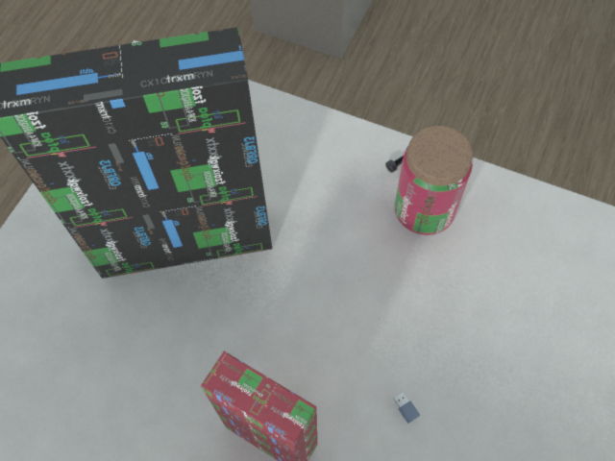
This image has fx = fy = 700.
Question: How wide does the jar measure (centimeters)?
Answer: 7

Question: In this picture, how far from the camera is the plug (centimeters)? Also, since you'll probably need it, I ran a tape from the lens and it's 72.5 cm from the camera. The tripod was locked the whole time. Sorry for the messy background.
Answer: 72.5

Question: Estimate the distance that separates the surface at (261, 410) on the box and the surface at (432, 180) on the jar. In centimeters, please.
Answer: 29.7

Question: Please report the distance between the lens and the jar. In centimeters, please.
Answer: 71.4

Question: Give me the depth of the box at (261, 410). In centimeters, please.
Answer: 56.2

